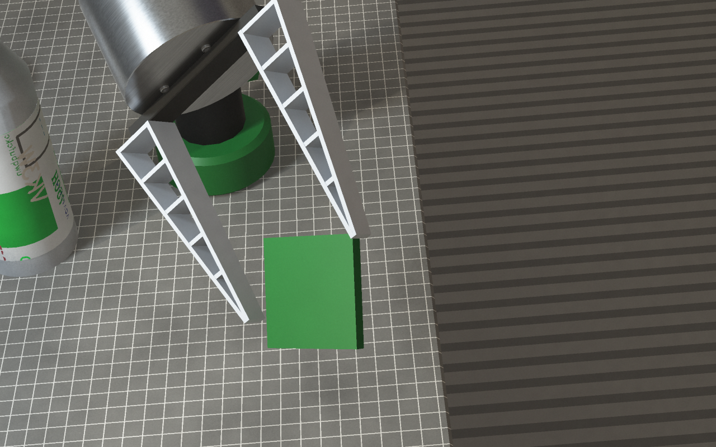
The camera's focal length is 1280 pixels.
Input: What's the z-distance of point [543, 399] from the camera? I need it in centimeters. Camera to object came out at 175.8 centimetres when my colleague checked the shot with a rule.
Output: 175.8
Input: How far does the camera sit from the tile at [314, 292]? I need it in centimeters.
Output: 60.8
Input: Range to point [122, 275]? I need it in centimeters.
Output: 84.8
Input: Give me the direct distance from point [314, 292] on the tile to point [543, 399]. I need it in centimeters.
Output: 120.1
